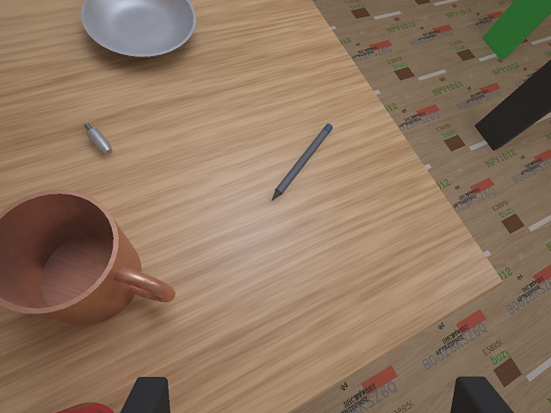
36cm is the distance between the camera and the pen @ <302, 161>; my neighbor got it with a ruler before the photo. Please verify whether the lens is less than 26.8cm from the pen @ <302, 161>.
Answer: no
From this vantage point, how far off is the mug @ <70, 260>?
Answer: approx. 29cm
